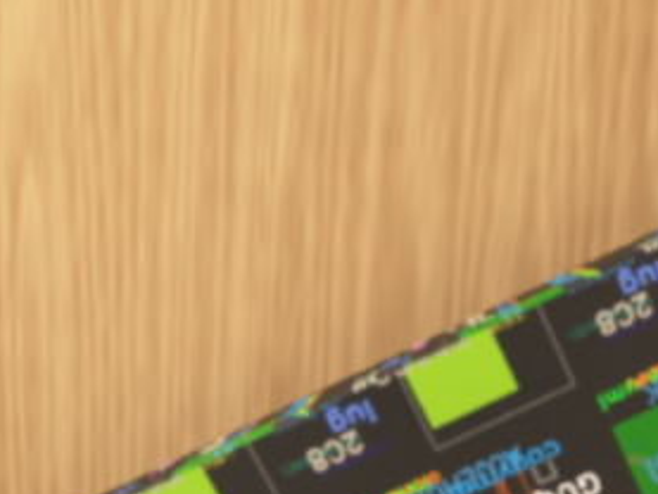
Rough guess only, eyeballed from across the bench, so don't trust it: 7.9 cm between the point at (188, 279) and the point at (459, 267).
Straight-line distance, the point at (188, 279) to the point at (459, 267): 5.8 cm.
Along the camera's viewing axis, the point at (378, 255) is 15.6 cm out.
